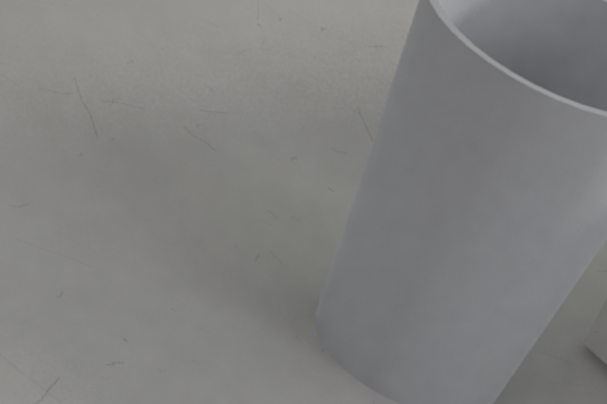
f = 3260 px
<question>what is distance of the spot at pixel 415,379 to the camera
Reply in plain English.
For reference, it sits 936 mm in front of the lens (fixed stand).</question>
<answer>Based on your figure, 936 mm.</answer>
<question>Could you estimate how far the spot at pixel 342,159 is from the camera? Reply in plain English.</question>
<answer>It's 1058 mm away.</answer>
